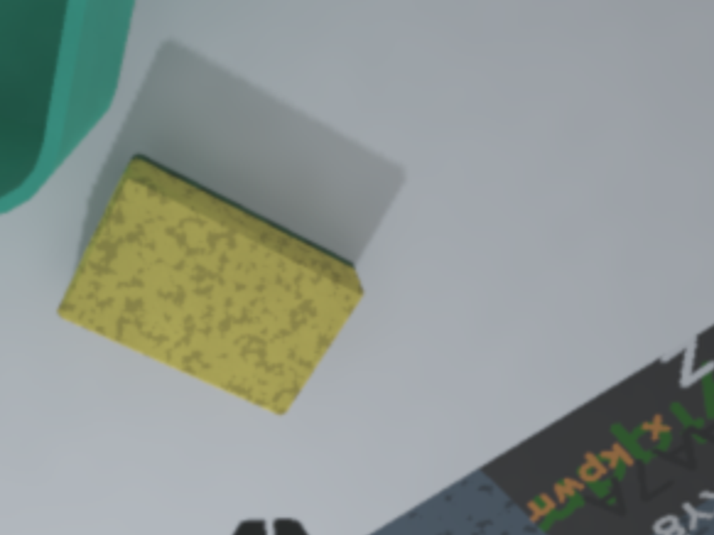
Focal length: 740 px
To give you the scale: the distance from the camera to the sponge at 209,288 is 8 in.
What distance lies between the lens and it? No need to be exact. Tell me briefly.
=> 8 in from the camera.
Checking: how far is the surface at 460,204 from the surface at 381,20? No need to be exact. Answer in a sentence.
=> It comes to 2 in.
